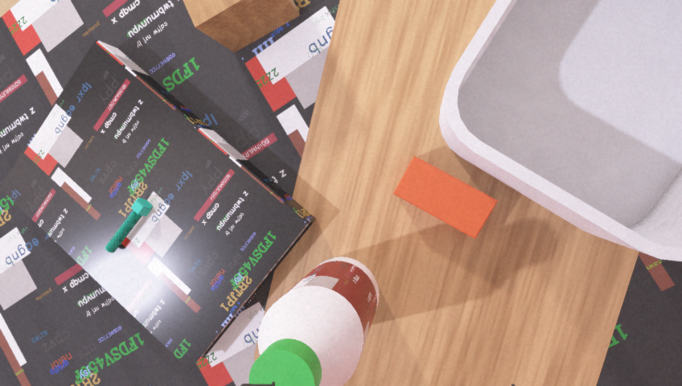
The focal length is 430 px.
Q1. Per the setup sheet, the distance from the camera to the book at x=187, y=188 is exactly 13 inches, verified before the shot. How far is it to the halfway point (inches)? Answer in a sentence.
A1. It works out to 6.5 inches.

